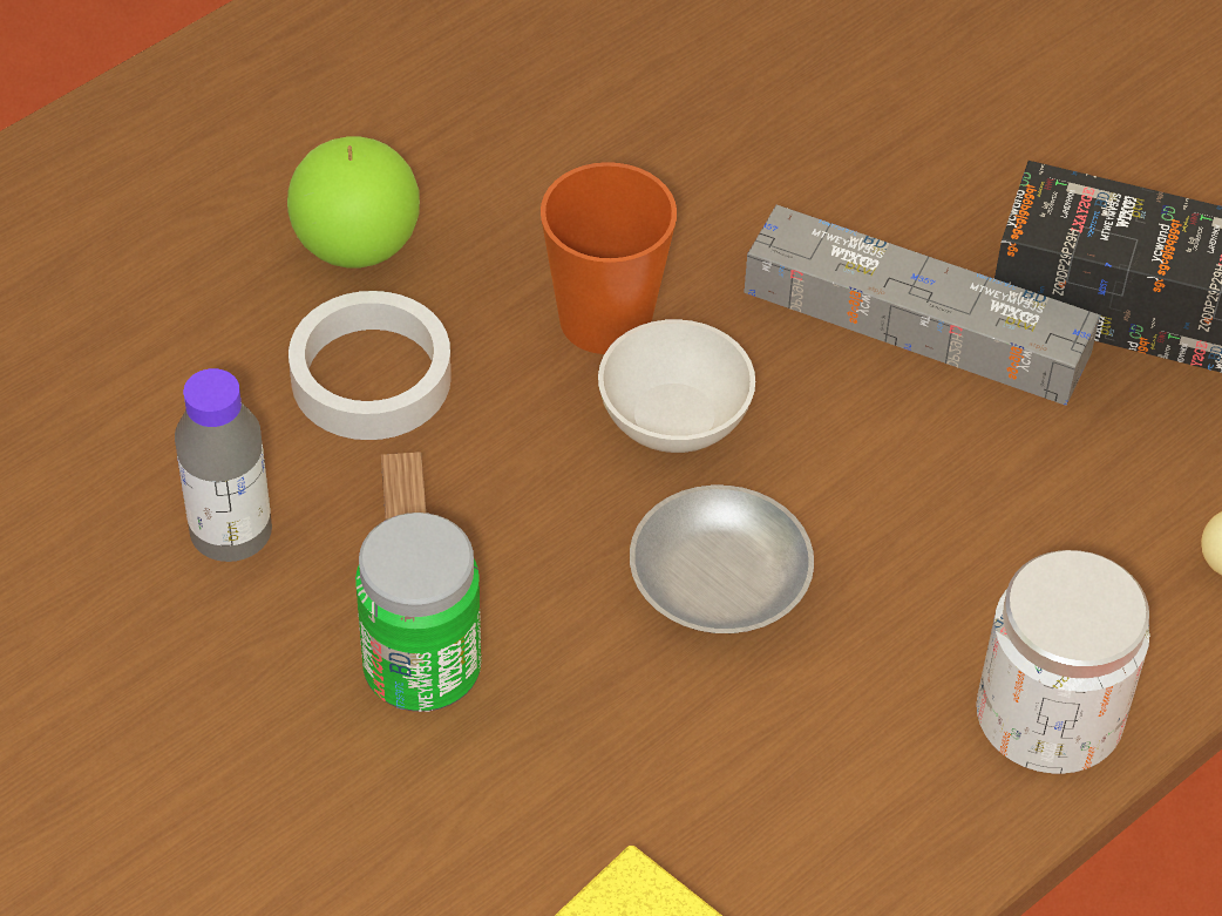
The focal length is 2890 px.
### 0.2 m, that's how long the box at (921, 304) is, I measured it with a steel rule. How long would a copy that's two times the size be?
That would be 0.4 m.

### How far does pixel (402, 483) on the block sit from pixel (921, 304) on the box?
I get 0.31 m.

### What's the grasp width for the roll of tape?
0.09 m wide.

